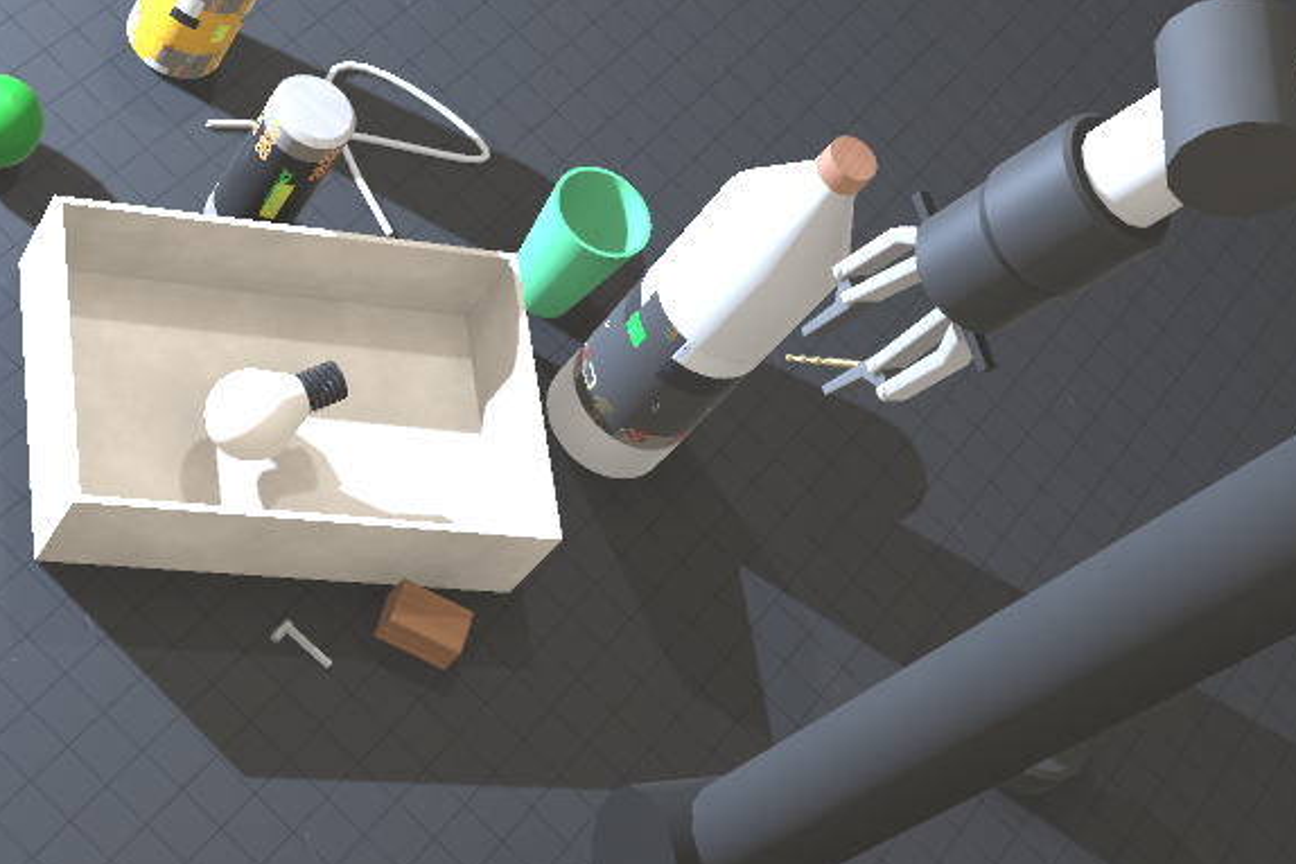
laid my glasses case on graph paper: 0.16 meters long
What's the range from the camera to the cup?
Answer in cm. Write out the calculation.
True span: about 9.2 cm
Edge pixels: (522, 279), (631, 188)
Span in the image = sqrt((631 - 522)^2 + (279 - 188)^2) = 142 px
Focal length: about 2640 px
Depth = focal length * true span / span in the image = 2640 * 9.2 / 142 = 171.0 cm
